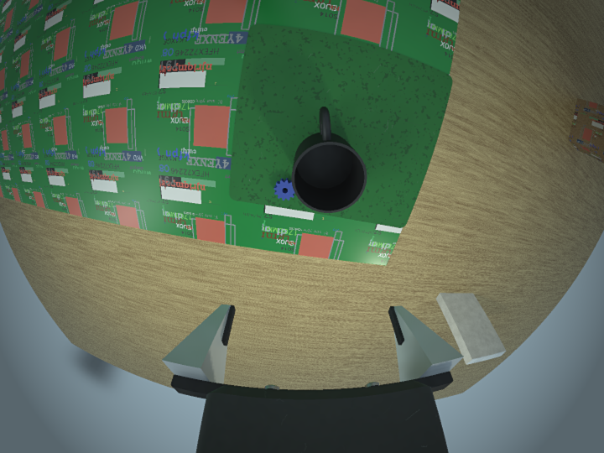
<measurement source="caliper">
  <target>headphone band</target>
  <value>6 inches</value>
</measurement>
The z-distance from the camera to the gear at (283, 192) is 13.3 inches.
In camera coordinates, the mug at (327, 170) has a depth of 12.8 inches.
